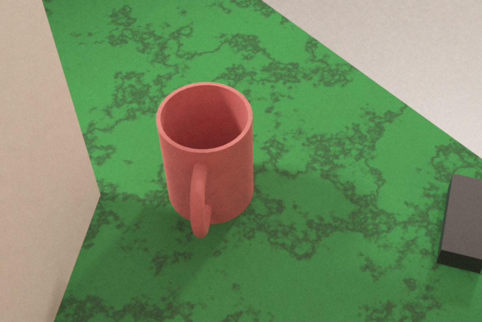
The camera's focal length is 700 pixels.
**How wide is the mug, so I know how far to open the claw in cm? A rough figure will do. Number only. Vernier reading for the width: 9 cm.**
9

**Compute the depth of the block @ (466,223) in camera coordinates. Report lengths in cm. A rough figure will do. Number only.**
73

